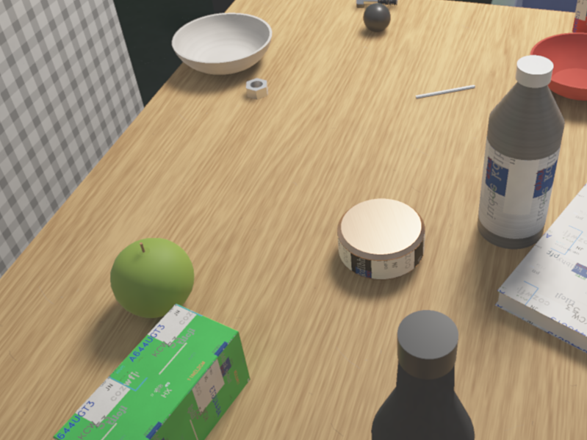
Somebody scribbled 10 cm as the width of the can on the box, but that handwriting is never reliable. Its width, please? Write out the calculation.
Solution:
Depth: about 68.0 cm
Edges: (338, 239), (424, 239)
Apparent span = 424 - 338 = 86 px
Focal length: about 720 px
Real span = depth * apparent span / focal length = 68.0 * 86 / 720 = 8.1 cm
